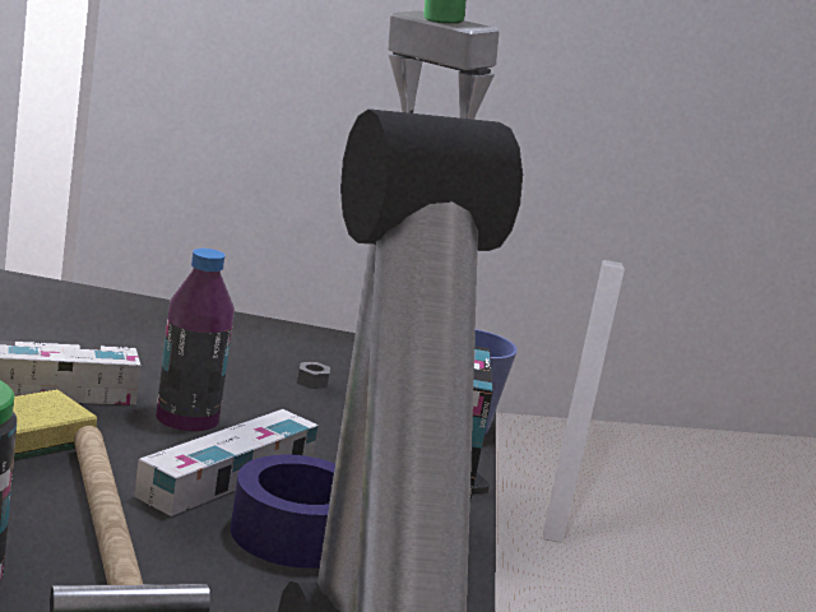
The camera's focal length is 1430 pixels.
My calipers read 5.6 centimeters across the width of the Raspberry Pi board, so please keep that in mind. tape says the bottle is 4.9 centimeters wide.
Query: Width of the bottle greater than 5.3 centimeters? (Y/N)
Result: N
